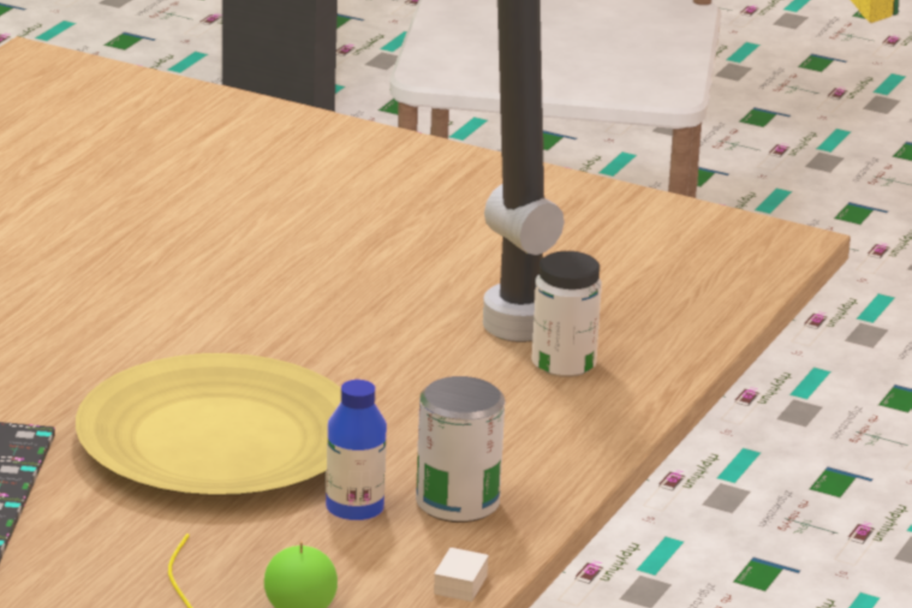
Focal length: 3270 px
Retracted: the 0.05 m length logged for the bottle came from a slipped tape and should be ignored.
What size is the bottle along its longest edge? Estimated 0.13 m.
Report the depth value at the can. Estimated at 2.81 m.
